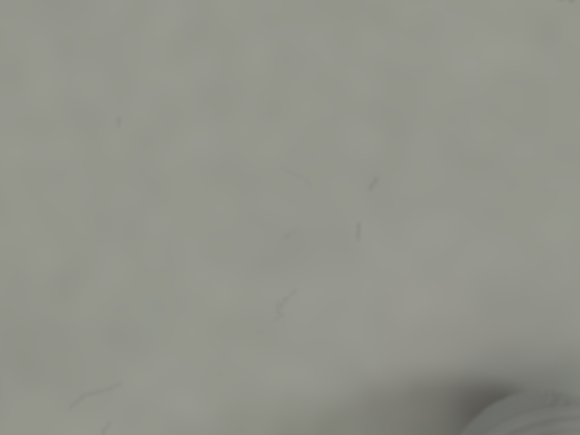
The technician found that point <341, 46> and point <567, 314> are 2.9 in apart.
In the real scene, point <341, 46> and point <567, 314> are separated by 2.9 in, point to point.
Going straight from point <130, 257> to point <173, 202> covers 0.6 in.
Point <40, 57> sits 5.1 in from the camera.
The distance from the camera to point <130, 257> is 5.8 in.
